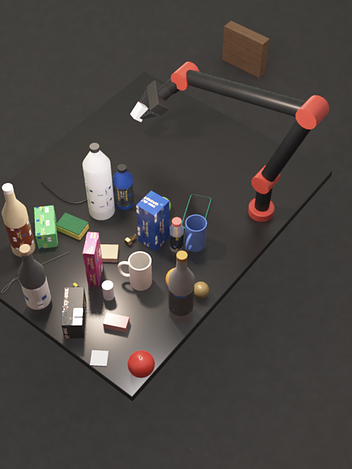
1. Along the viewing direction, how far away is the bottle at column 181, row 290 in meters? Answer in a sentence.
Relative to the camera, the bottle at column 181, row 290 sits at a depth of 2.08 m.
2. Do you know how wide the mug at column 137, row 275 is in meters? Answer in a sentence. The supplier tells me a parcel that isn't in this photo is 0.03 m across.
Width-wise, the mug at column 137, row 275 comes in at 0.09 m.
